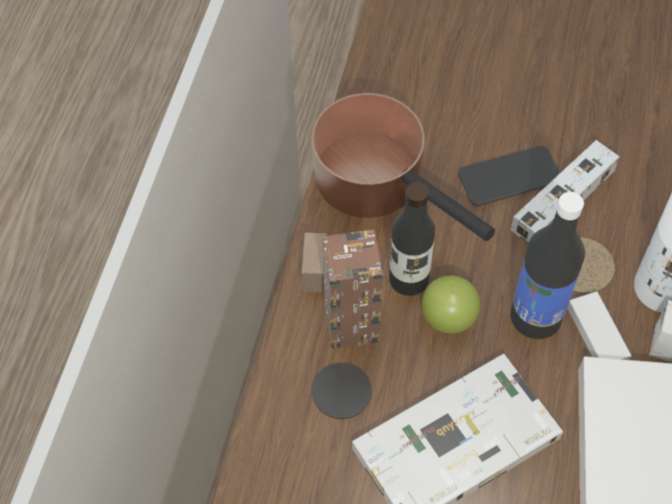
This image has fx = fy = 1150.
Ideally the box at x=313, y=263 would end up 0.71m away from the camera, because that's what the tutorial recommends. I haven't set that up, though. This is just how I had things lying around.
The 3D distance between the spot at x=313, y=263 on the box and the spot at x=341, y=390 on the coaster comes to 0.19m.
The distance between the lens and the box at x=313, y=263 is 1.66m.
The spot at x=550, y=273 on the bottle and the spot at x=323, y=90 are 1.6m apart.
